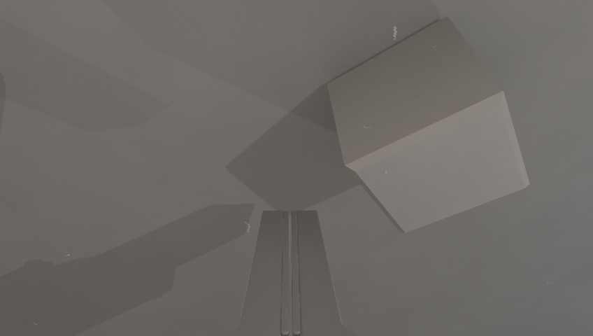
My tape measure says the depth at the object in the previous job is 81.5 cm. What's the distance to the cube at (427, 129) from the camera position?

7.4 cm

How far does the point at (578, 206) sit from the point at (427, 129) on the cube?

12.2 cm

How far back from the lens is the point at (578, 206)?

15.5 cm

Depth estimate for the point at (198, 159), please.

11.9 cm

